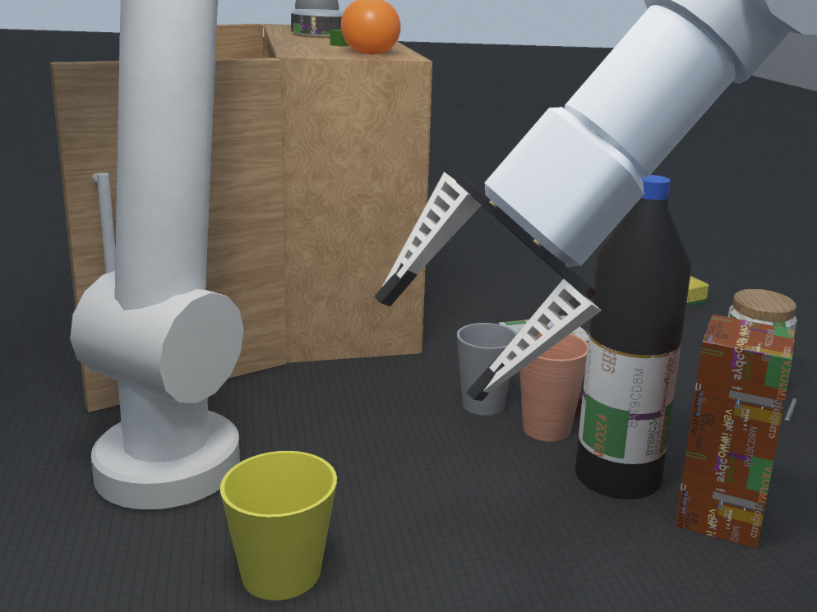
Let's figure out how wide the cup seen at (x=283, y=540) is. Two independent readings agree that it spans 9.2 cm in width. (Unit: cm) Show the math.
True span ≈ 9.2 cm, as given
No estimate is needed, so the answer is 9.2 cm.
